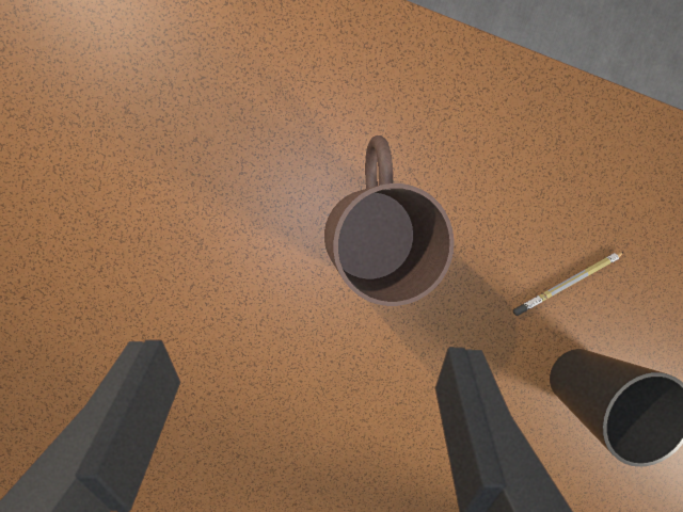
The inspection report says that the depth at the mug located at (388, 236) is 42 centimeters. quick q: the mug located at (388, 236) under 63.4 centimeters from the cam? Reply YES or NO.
YES
